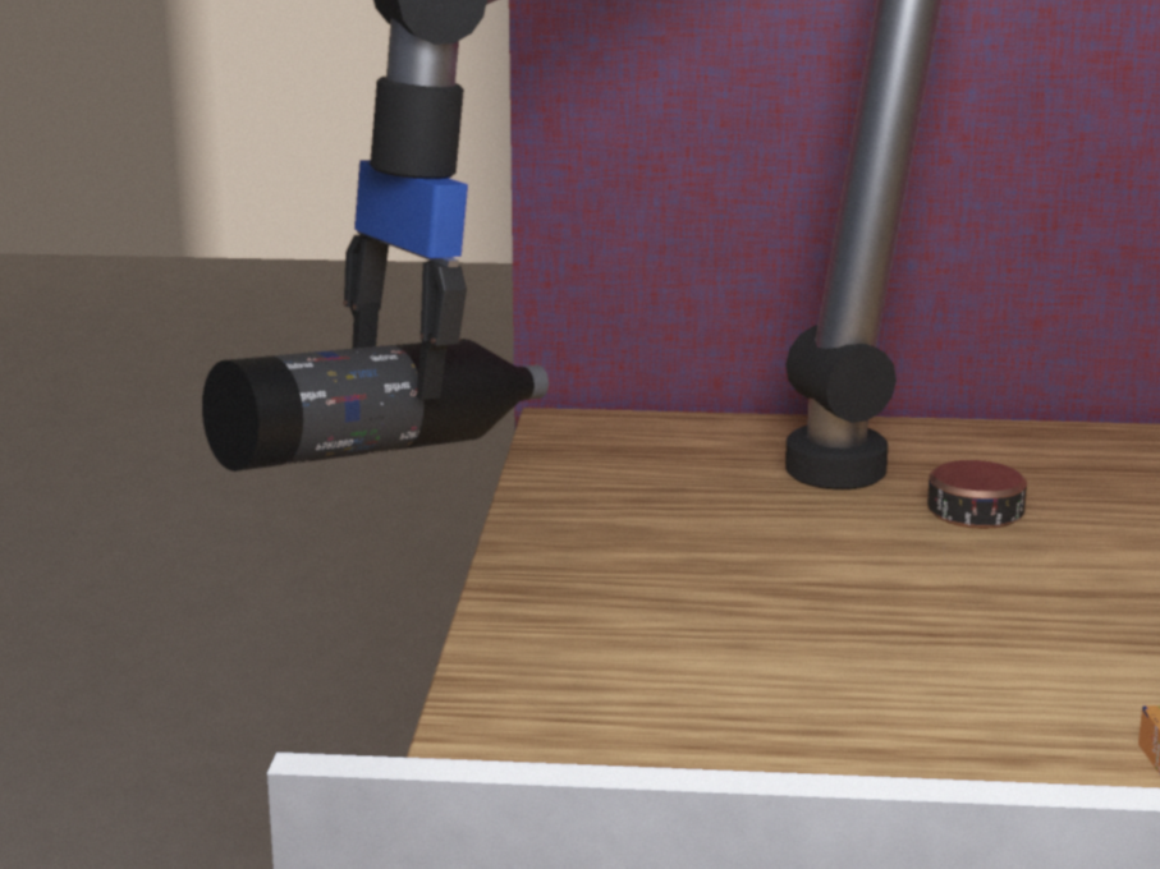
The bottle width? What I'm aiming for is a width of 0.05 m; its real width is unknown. The bottle has a width of 0.09 m.
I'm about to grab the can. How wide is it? The can measures 0.08 m across.
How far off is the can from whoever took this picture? Measured from the camera, the can is 1.62 m away.
